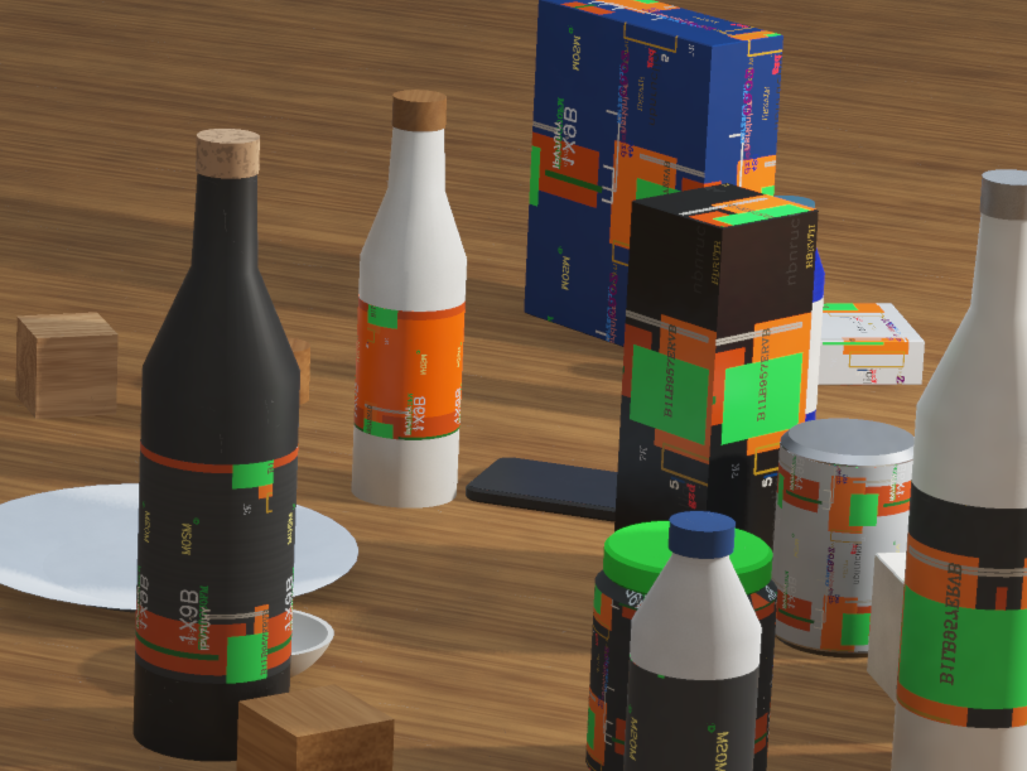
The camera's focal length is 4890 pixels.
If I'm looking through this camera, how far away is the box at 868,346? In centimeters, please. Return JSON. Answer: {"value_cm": 302}
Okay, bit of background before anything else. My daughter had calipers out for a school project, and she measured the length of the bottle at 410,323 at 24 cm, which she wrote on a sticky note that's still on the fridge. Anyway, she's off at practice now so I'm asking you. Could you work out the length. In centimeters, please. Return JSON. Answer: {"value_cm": 24}
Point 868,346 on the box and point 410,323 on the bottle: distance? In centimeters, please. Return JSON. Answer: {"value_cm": 42}
